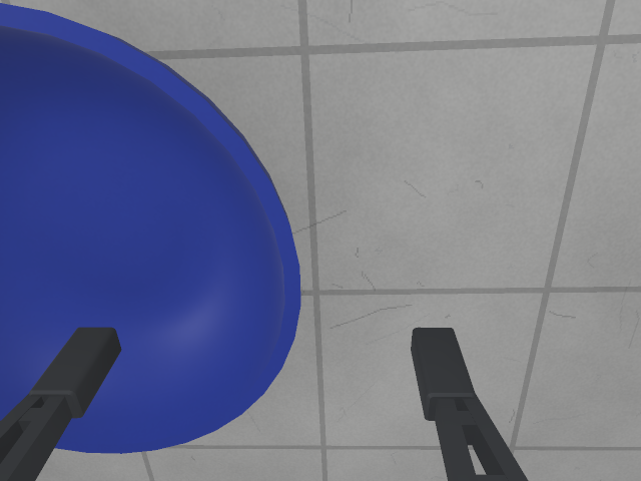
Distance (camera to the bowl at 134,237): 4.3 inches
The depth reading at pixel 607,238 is 4.3 inches.
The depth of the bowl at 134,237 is 4.3 inches.
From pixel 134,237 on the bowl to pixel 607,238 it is 4.3 inches.
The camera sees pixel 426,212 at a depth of 4.3 inches.
